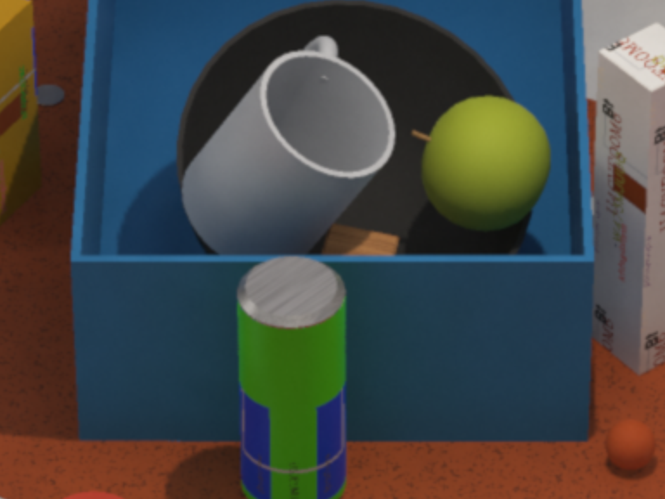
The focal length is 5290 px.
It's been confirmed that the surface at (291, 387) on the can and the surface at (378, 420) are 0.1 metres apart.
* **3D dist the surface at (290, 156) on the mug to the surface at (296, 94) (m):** 0.07
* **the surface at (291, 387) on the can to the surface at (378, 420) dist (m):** 0.1
